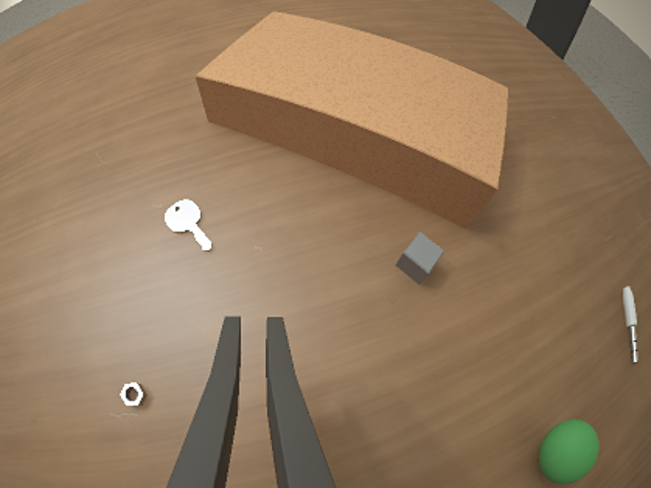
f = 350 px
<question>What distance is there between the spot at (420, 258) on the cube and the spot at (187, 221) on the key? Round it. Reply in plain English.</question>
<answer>That's roughly 0.15 m.</answer>
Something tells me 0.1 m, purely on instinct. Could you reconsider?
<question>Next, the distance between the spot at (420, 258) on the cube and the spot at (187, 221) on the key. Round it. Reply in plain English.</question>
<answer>Estimated: 0.15 m.</answer>
